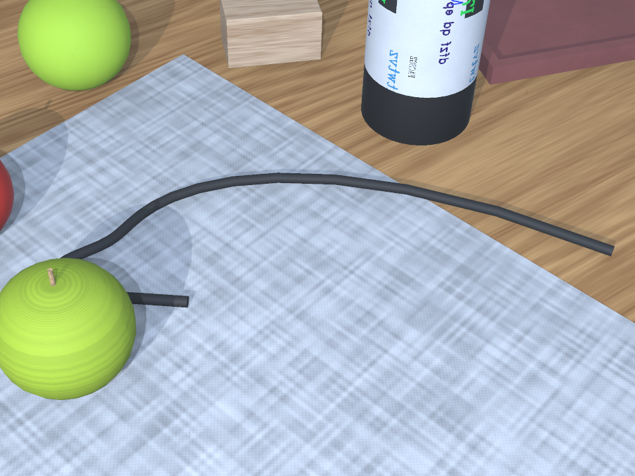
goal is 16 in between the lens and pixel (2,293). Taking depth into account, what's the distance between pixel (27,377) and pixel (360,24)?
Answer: about 16 in
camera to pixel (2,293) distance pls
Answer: about 19.5 in
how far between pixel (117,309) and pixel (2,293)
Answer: about 2.2 in
